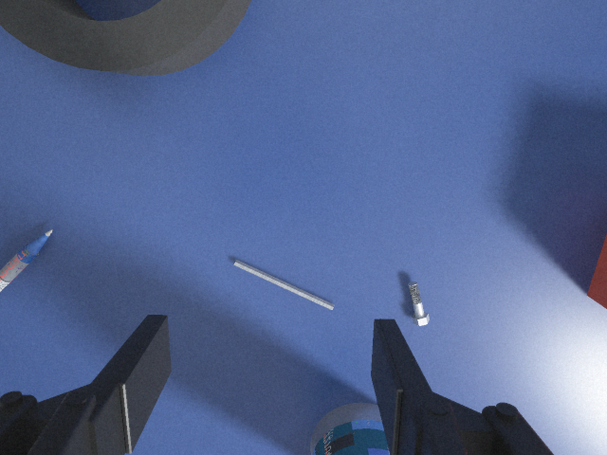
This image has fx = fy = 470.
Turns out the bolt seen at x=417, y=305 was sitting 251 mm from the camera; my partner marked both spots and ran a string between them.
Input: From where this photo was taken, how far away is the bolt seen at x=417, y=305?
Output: The camera is separated from the bolt seen at x=417, y=305 by 251 mm.
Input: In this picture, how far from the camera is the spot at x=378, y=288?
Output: The distance between the lens and the spot at x=378, y=288 is 255 mm.
